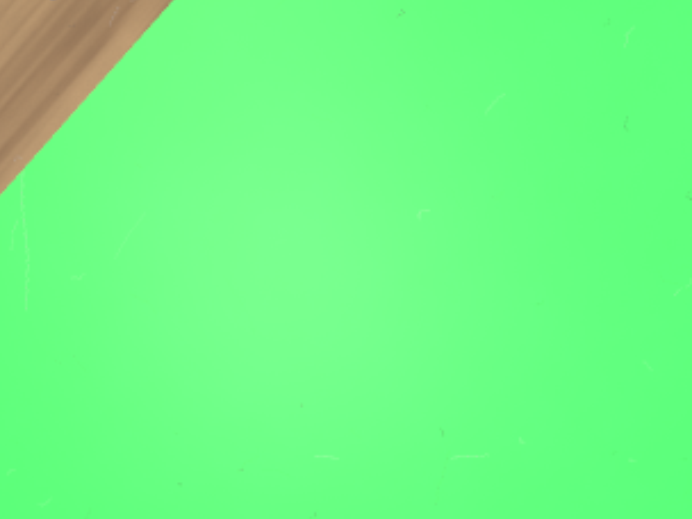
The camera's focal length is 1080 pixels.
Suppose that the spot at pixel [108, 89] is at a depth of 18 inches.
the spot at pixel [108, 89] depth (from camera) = 18 inches
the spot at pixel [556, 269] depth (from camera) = 20.1 inches
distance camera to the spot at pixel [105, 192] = 18.5 inches
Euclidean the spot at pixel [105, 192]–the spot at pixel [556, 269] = 8.2 inches
